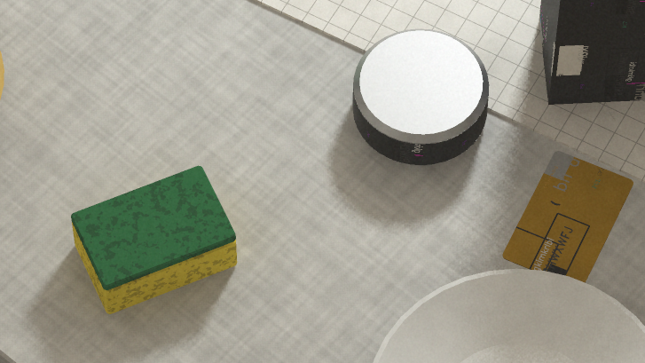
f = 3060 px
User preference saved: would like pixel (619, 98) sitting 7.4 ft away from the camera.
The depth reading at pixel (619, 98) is 6.4 ft.
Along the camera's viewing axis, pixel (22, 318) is 6.1 ft out.
